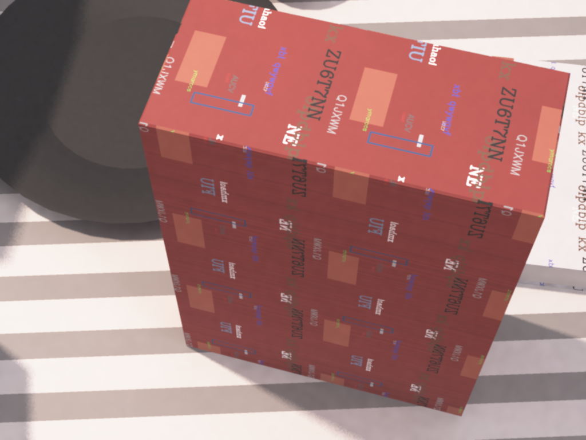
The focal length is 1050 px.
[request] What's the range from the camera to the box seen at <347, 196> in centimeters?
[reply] around 39 centimetres
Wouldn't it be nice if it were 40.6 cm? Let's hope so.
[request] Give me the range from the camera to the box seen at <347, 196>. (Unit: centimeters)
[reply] around 39 centimetres
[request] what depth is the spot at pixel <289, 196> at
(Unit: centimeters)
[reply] around 40.1 centimetres
